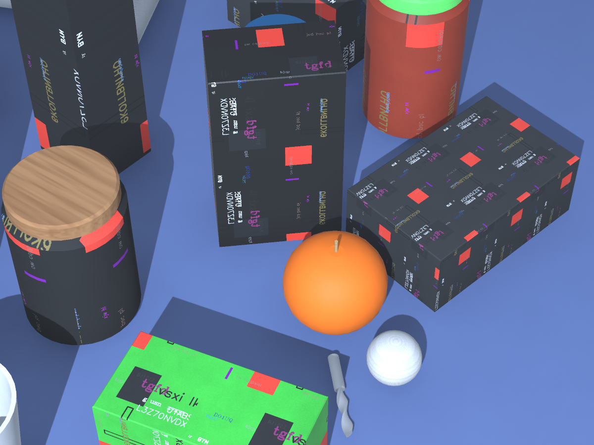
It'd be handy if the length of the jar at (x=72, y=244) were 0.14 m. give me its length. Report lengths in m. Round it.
Estimated 0.15 m.
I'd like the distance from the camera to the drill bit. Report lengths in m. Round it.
0.93 m, roughly.
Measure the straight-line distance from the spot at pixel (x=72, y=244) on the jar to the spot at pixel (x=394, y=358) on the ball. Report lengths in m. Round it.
Roughly 0.24 m in a straight line.
